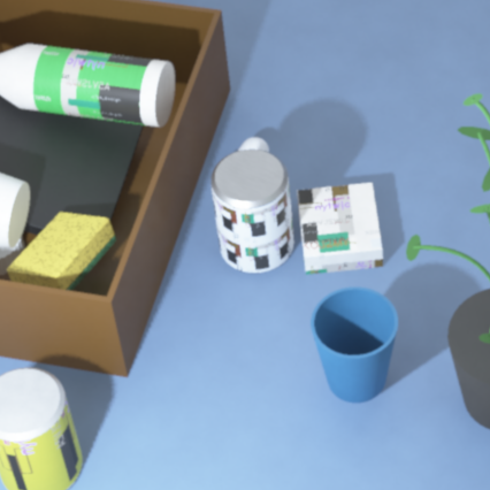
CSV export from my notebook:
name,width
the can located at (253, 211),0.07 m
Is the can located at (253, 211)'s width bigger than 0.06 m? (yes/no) yes
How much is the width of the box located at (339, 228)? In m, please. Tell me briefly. 0.07 m
